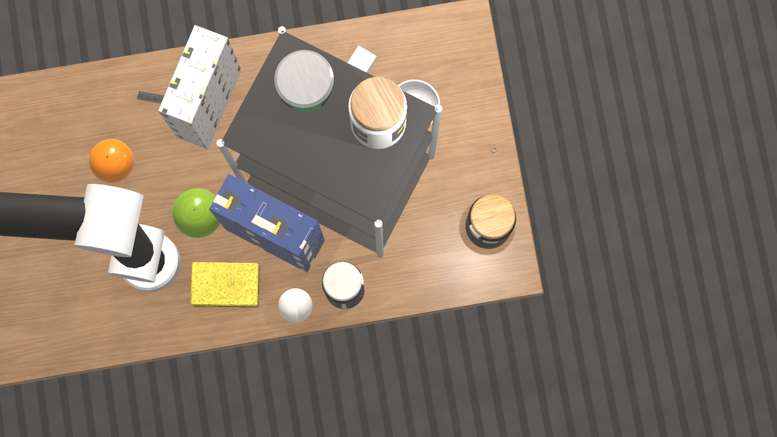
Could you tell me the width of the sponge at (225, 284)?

0.07 m

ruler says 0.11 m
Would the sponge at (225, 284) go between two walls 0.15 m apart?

yes

